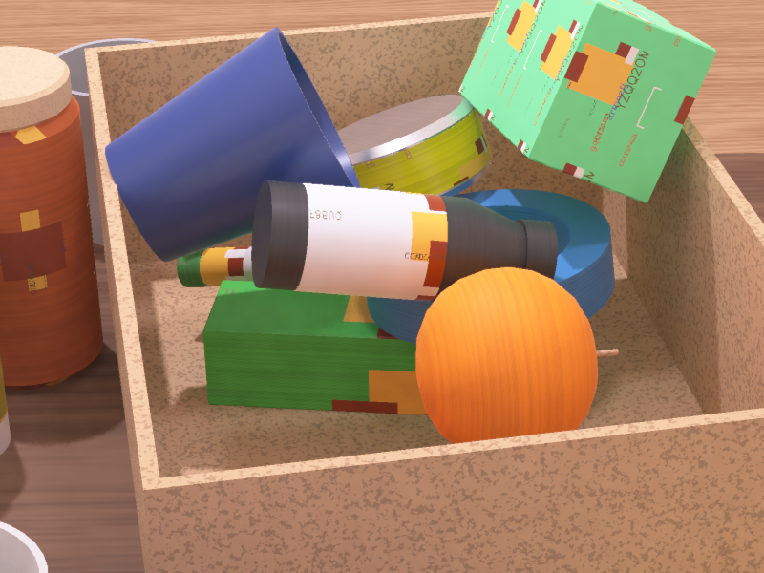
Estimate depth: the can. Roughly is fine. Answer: 99 cm.
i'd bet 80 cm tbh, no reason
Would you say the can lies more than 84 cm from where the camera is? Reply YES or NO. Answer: YES.
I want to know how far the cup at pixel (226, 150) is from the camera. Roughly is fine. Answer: 91 cm.
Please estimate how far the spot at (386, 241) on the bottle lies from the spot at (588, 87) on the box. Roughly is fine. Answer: 12 cm.
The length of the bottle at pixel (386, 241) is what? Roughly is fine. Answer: 13 cm.
